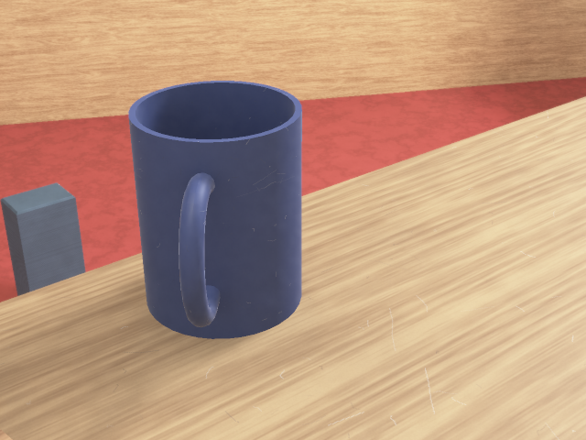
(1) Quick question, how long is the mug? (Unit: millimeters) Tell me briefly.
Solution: close to 122 mm
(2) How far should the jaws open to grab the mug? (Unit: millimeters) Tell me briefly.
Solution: 74 mm
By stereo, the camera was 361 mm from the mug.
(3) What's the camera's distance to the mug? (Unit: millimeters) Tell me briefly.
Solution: 361 mm from the camera.
